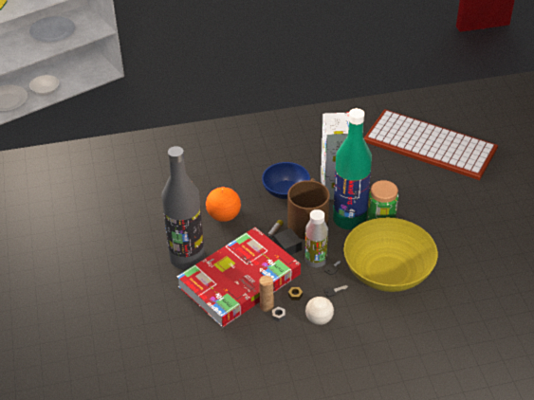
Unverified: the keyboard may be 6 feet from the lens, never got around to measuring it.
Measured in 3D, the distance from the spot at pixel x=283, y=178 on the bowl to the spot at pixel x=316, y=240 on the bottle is 1 foot.
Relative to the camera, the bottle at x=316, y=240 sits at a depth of 6 feet.
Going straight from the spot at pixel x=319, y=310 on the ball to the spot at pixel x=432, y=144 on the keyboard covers 2 feet.
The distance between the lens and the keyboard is 8 feet.
